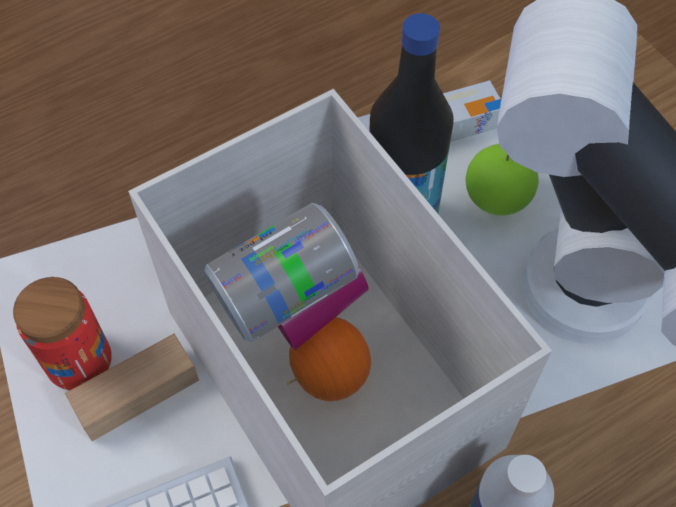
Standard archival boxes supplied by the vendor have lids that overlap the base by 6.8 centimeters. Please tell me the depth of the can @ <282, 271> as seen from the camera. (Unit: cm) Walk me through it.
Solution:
True span ≈ 11.2 cm
Edges: (223, 306), (343, 234)
Span in pixels = √((343 - 223)² + (306 - 234)²) = 140 px
Focal length ≈ 940 px
Distance = focal length × true span / span in pixels = 940 × 11.2 / 140 = 75.2 cm
